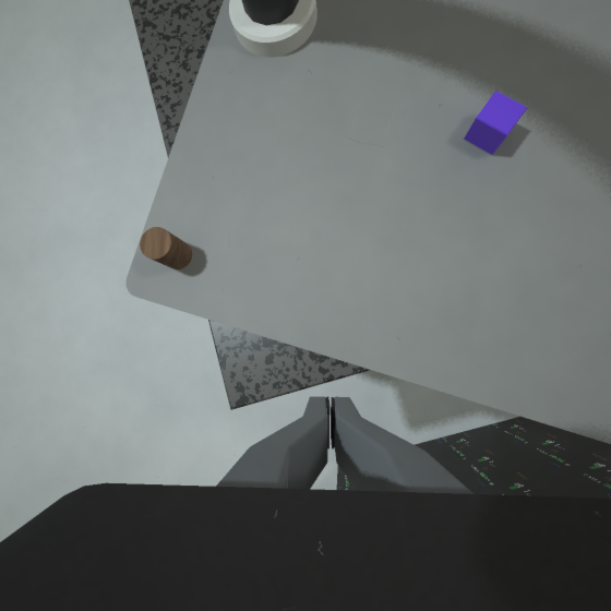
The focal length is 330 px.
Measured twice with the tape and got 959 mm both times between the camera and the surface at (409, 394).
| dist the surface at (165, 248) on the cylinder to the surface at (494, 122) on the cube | 278 mm |
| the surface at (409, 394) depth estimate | 959 mm |
